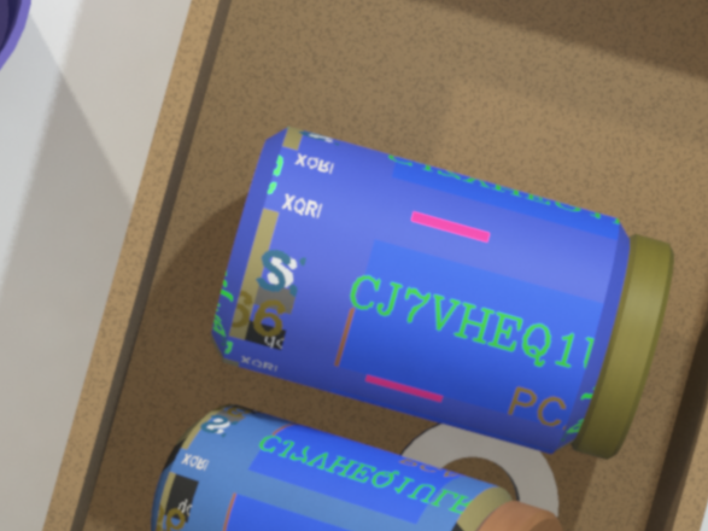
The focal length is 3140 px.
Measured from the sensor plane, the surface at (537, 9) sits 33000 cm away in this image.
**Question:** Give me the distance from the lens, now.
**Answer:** 33000 cm can't be right. It looks like about 106.9 cm.

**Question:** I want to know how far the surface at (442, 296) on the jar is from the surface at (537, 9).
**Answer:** 13.2 cm

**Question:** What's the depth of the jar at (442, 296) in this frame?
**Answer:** 98.5 cm

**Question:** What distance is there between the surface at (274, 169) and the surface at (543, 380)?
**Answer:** 10.8 cm

